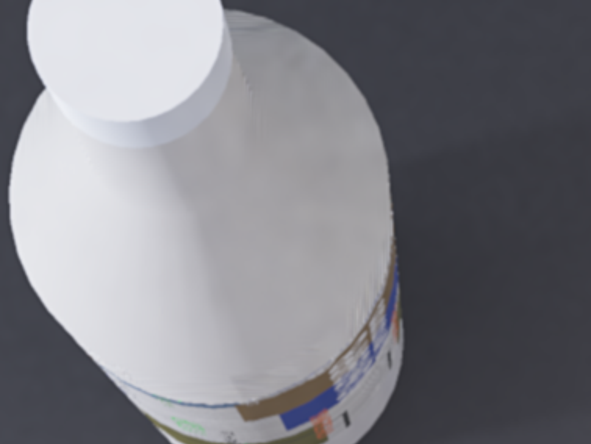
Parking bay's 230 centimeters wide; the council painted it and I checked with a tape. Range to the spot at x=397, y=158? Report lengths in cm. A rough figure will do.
67
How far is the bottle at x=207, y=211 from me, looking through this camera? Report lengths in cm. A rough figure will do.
43
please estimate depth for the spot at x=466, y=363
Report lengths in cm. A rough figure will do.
66
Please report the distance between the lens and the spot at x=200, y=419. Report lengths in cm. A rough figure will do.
54
